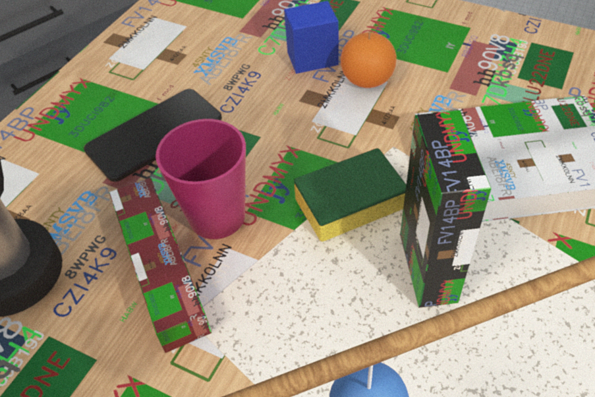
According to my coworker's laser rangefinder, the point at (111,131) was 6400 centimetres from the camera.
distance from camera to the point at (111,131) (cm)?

About 74.7 centimetres, going by the photo. Is 6400 centimetres a typo?

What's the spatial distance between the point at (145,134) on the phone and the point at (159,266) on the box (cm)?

21.6 centimetres.

